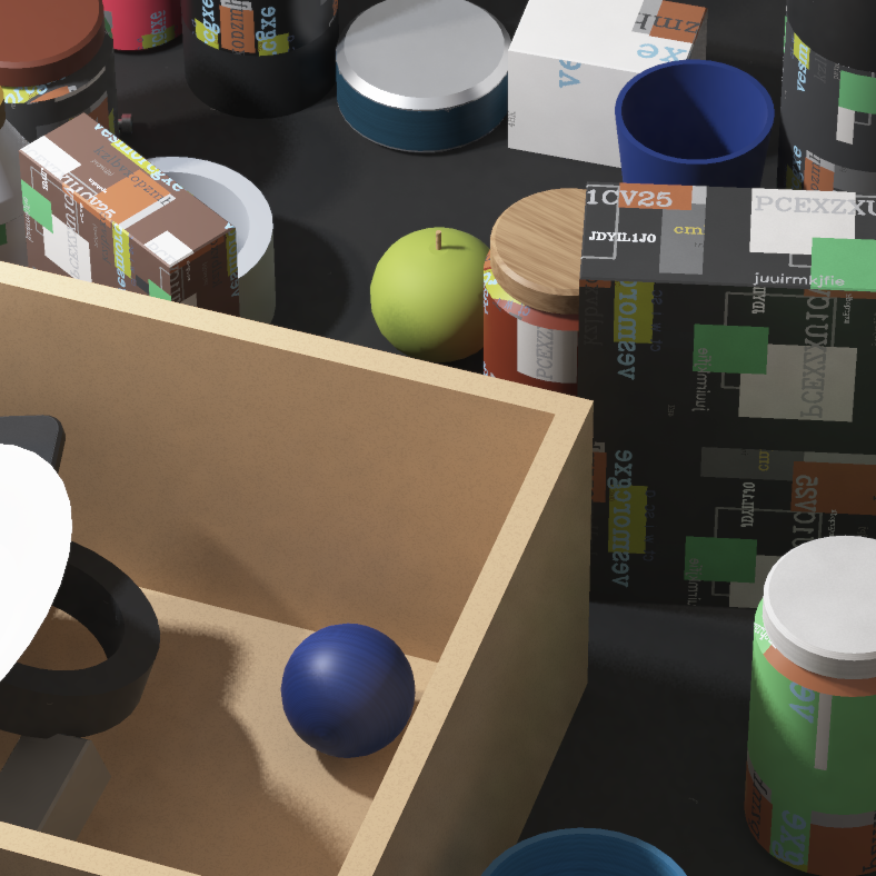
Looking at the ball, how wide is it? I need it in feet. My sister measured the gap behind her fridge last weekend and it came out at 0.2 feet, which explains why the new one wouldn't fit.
0.2

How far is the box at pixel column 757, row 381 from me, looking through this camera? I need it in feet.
6.9

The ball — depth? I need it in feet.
6.9

